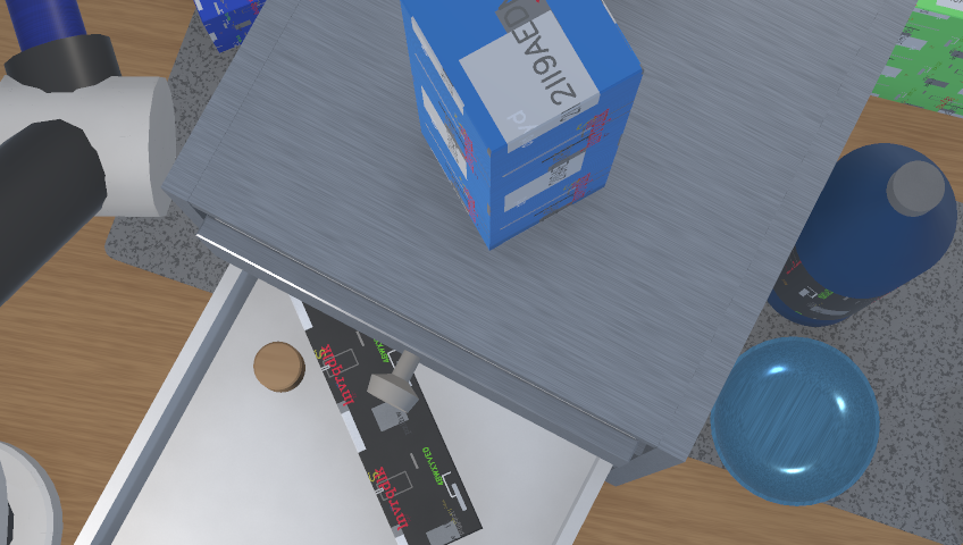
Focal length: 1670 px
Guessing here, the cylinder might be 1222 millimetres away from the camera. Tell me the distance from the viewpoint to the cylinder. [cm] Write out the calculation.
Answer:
Physical size ≈ 3.0 cm
Opposite edges: (258, 351), (300, 382)
Size in the image = √((300 - 258)² + (382 - 351)²) = 52 px
Distance = focal length × physical size / size in the image = 1670 × 3.0 / 52 = 96.3 cm
